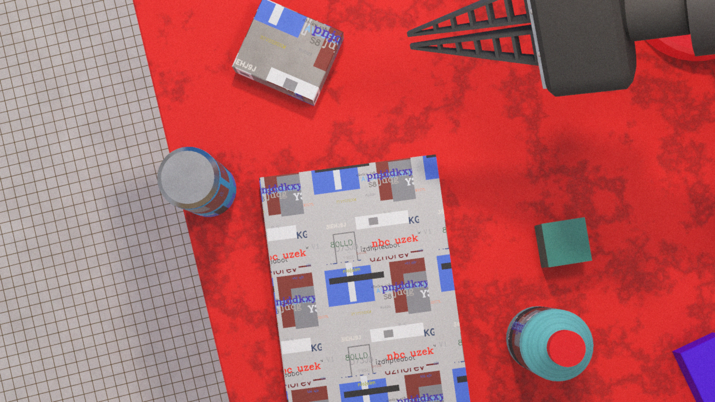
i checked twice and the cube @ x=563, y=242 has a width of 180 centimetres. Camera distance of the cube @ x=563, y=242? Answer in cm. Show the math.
180 centimetres can't be right, so I'll go by the picture.
Actual size ≈ 4.6 cm
Edge pixels: (538, 246), (587, 238)
Apparent size = √((587 - 538)² + (246 - 238)²) = 50 px
Focal length ≈ 1070 px
Depth = focal length × actual size / apparent size = 1070 × 4.6 / 50 = 98.4 cm
